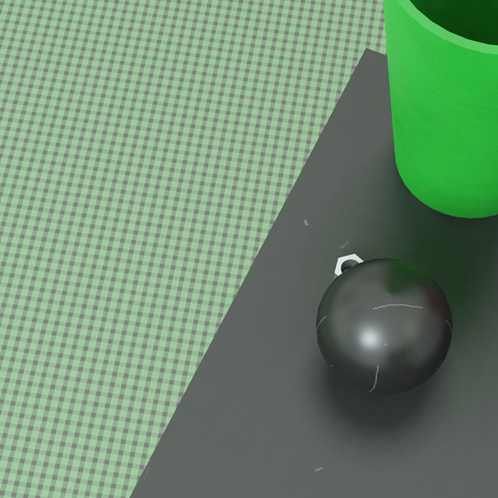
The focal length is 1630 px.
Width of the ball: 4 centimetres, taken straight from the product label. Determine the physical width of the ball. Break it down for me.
Real size = 4.0 cm (from the question)
No estimate is needed, so the answer is 4.0 cm.
